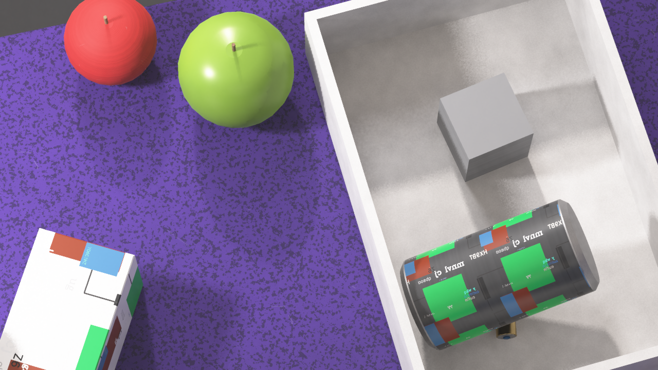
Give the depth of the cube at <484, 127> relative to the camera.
1.56 meters
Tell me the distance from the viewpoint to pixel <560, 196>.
1.6 meters
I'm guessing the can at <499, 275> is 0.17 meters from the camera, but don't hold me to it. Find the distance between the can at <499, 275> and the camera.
1.5 meters
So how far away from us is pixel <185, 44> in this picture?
1.58 meters
